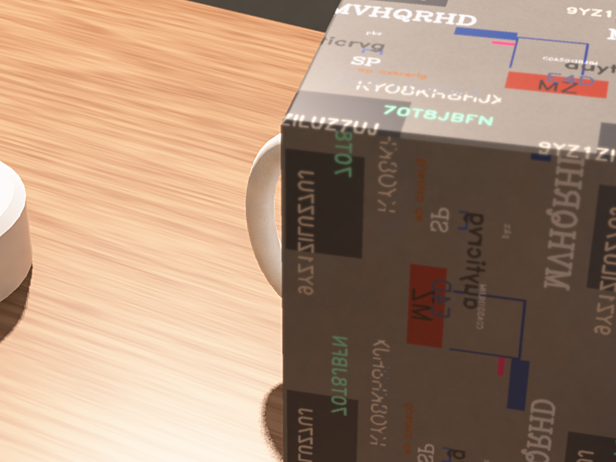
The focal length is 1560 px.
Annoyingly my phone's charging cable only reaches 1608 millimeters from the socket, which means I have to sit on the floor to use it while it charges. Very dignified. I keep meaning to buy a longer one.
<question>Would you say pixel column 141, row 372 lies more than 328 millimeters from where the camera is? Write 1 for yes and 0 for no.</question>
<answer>1</answer>
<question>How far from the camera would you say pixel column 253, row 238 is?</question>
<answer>Approx. 536 millimeters.</answer>
